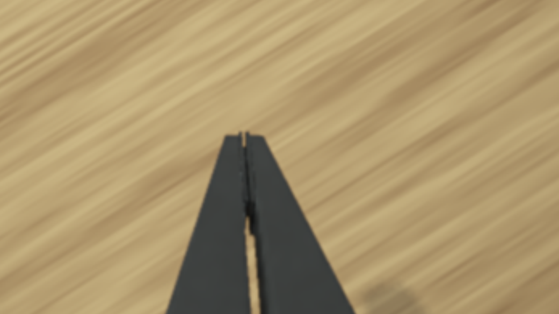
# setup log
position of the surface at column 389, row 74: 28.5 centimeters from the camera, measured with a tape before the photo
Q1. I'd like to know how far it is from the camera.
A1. 28.5 centimeters

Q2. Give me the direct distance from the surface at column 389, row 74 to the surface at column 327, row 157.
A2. about 5.3 centimeters

